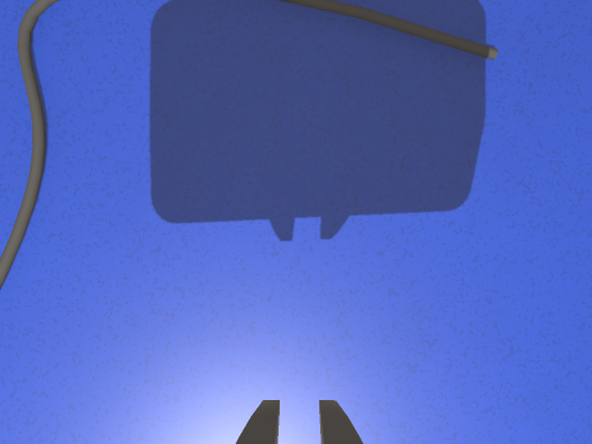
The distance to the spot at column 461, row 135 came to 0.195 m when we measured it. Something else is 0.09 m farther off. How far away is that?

0.285 m

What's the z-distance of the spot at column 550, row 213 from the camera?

about 0.196 m

